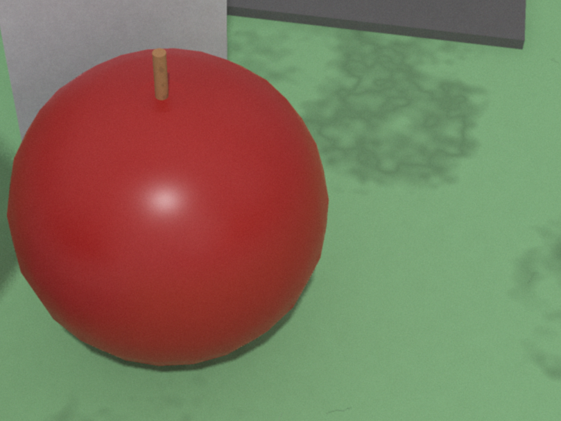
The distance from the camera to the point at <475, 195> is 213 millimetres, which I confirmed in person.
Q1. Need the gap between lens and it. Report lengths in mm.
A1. 213

